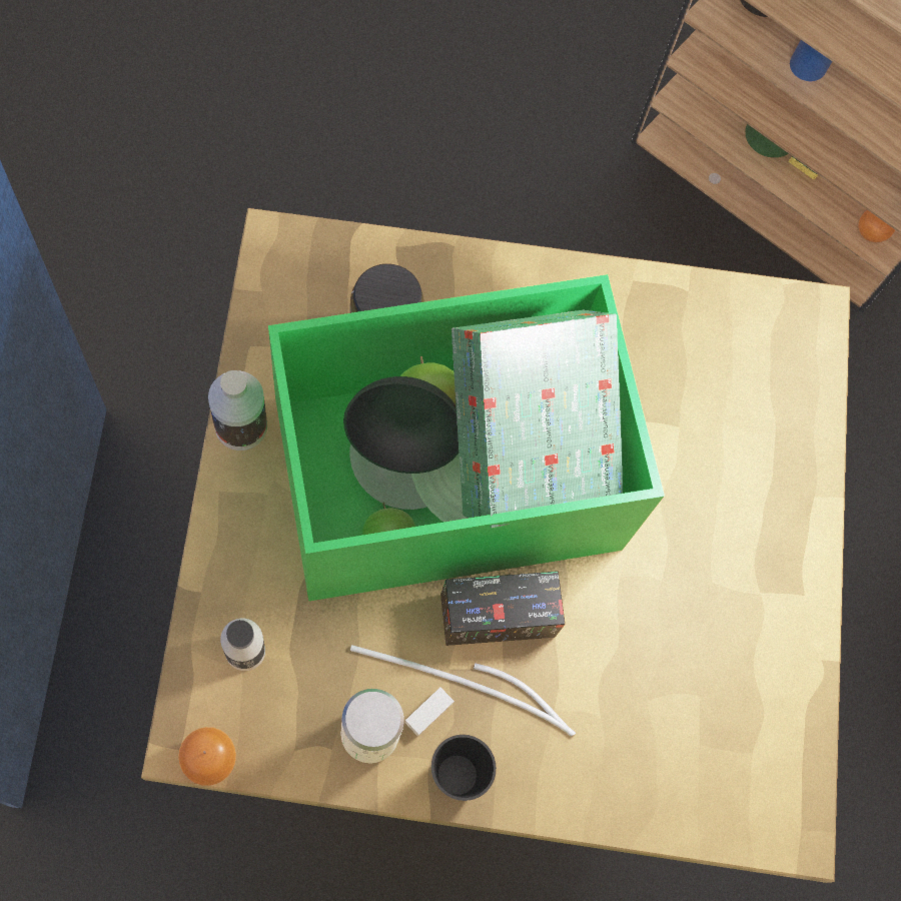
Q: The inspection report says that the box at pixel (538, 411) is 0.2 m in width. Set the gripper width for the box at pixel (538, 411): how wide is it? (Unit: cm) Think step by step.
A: Physical size ≈ 20.0 cm (your figure)
Answer: 20.0 cm
